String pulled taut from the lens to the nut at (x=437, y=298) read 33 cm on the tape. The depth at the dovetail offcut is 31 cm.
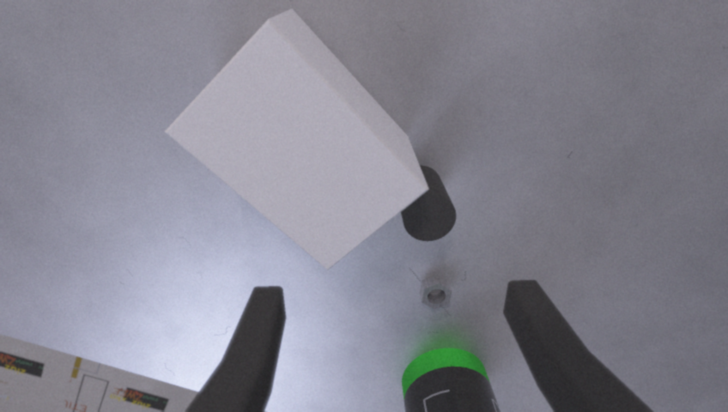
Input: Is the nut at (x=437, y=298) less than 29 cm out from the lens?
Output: Nope.
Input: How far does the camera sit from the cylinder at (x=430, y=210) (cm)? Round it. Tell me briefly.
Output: The camera is separated from the cylinder at (x=430, y=210) by 25 cm.
